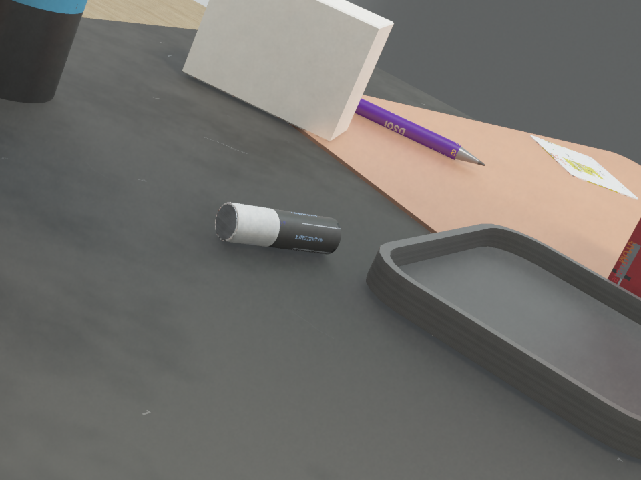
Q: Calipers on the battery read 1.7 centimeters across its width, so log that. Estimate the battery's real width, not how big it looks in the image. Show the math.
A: Actual size = 1.7 cm, as given
No estimate is needed, so the answer is 1.7 cm.
